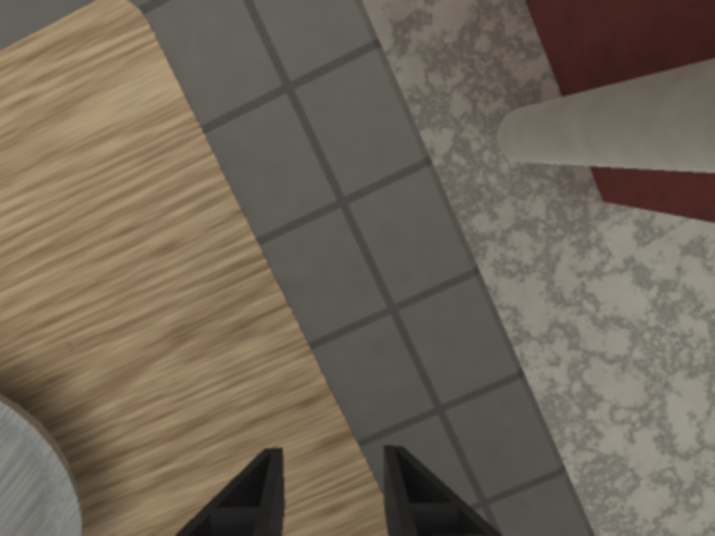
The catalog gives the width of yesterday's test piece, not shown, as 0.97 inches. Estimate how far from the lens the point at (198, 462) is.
7.2 inches

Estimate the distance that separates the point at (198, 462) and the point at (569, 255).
37.9 inches

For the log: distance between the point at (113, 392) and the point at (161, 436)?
0.8 inches

